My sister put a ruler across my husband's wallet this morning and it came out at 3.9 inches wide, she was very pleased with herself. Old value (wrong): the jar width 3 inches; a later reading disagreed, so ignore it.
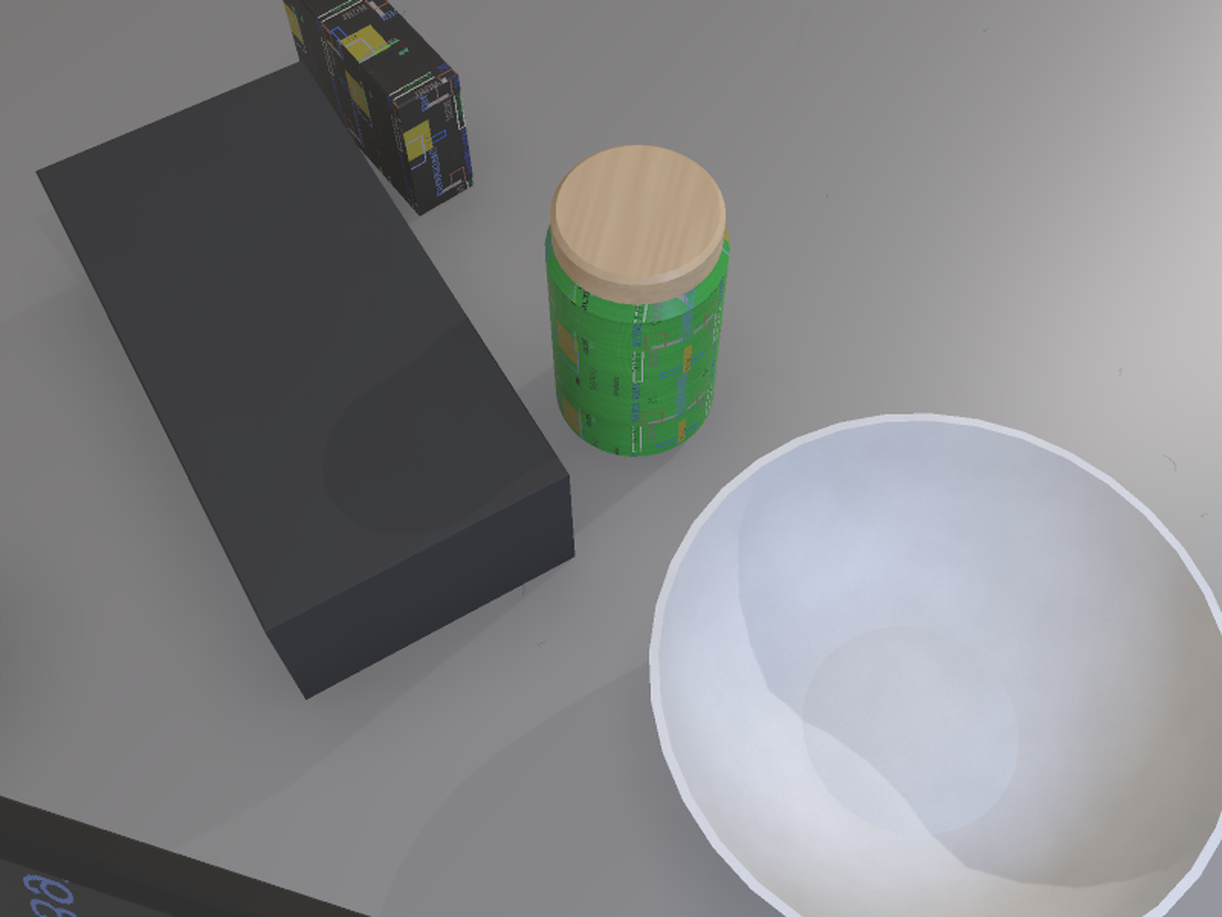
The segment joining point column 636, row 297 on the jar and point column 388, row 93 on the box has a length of 6.5 inches.
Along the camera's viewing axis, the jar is 18 inches out.
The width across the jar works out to 2.4 inches.
